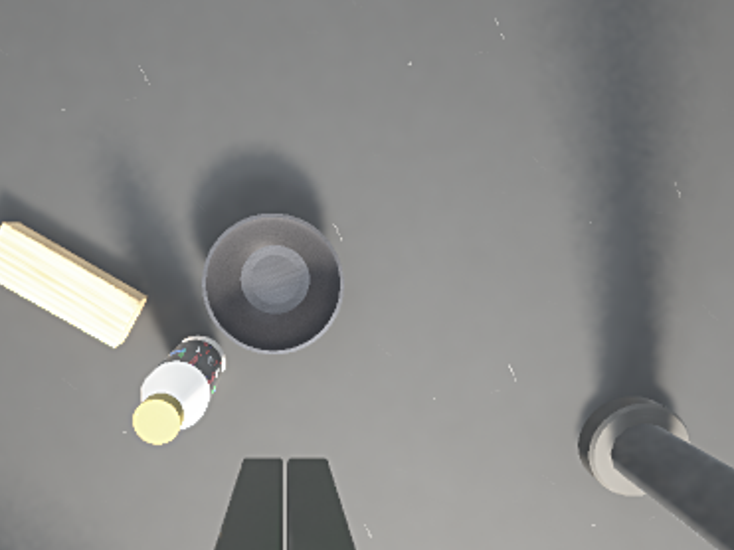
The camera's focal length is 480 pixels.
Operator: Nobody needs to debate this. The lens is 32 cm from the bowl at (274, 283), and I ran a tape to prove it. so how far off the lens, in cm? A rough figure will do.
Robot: 32 cm.
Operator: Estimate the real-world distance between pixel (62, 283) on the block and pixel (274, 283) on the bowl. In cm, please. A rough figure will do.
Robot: Approximately 14 cm.
